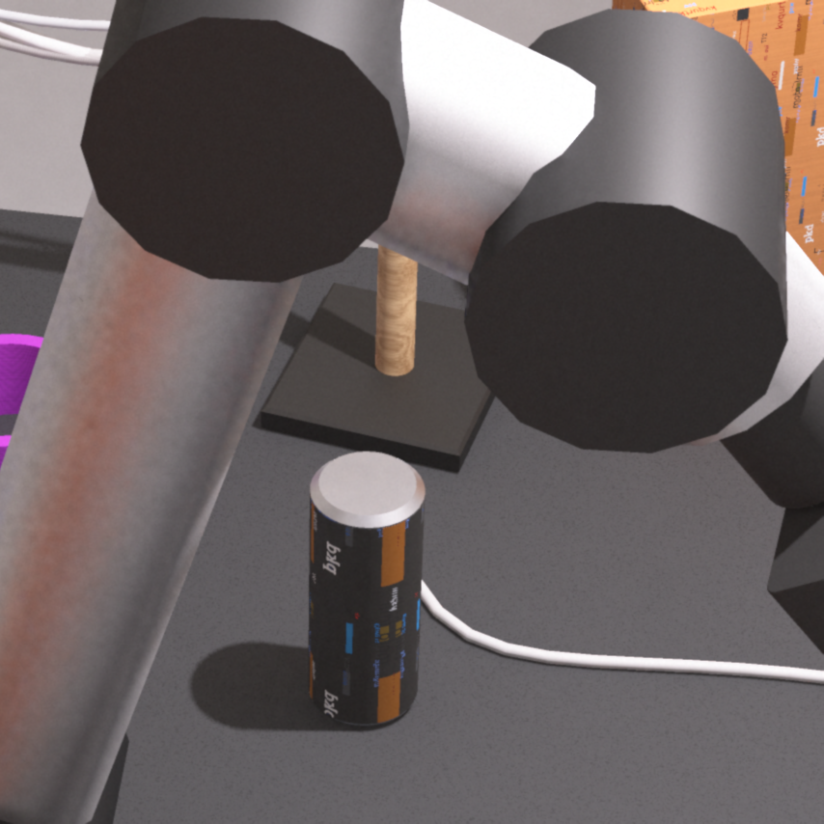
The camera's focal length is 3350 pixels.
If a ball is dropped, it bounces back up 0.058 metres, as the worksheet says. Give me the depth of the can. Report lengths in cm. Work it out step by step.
True span ≈ 5.2 cm
Edges: (309, 587), (421, 589)
Span in the image = √((421 - 309)² + (589 - 587)²) = 112 px
Depth = focal length × true span / span in the image = 3350 × 5.2 / 112 = 155.5 cm
